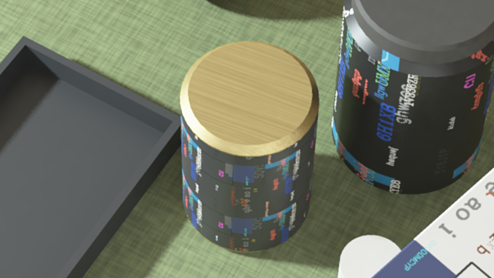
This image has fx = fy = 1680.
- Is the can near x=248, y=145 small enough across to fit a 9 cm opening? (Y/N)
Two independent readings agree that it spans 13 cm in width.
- N
